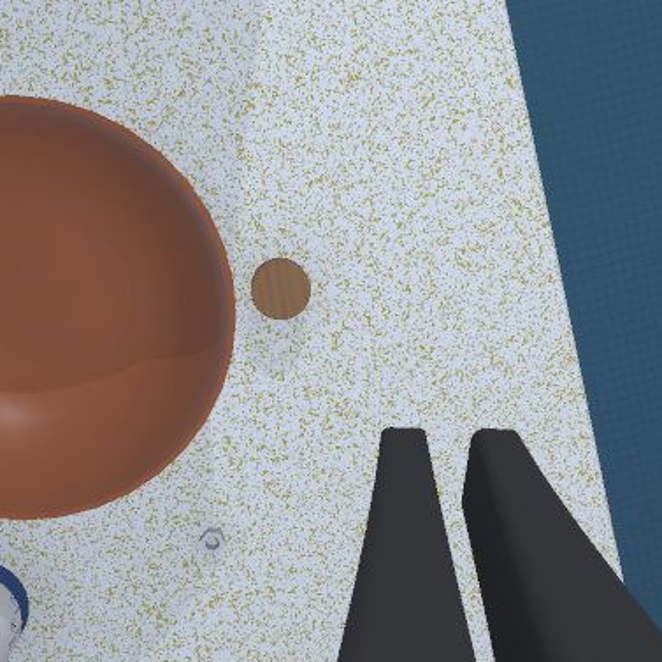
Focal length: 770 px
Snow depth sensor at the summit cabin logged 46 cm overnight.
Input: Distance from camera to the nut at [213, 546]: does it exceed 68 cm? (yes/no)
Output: No
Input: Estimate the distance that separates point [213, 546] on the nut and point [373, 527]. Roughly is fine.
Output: About 38 cm
